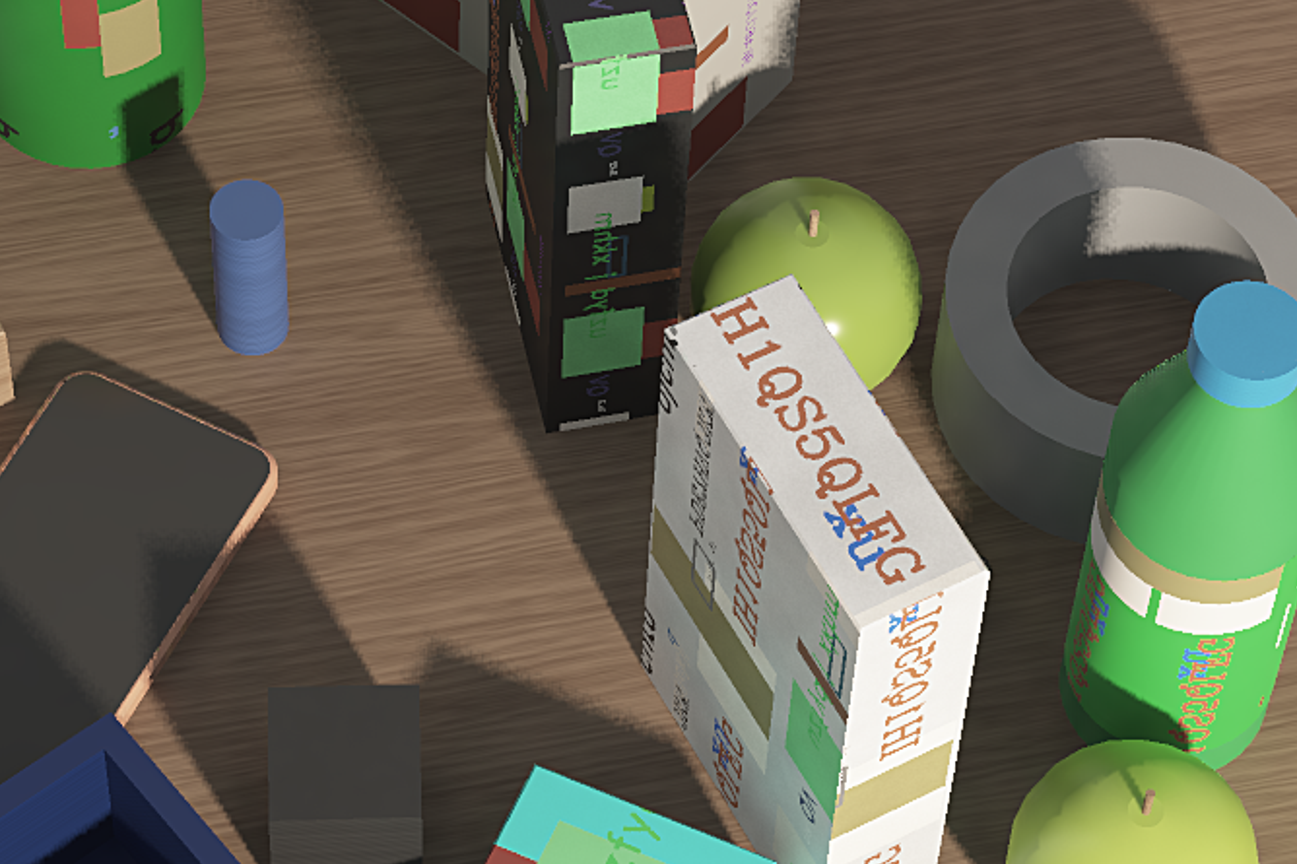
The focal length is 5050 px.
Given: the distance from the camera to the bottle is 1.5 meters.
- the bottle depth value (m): 1.5
